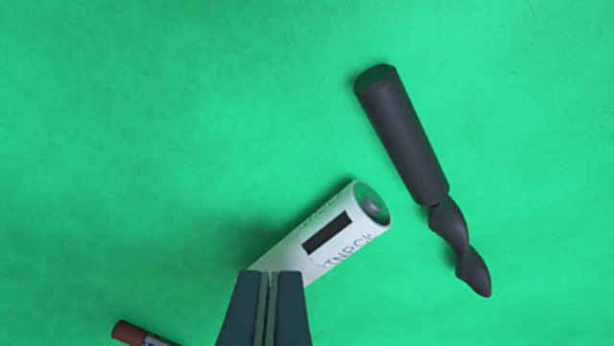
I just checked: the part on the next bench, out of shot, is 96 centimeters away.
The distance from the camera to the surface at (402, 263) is 15.4 centimeters.
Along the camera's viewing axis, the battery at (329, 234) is 12.1 centimeters out.
